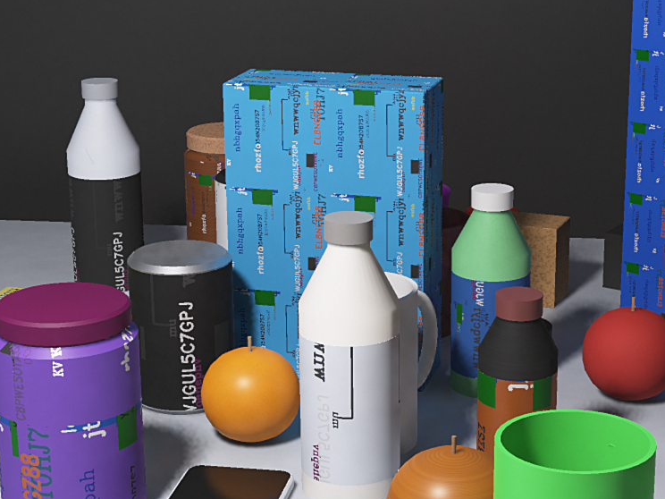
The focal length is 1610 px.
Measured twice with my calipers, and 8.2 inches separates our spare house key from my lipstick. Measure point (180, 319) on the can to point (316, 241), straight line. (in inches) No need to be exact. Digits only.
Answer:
5
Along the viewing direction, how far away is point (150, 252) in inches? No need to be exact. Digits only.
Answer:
45
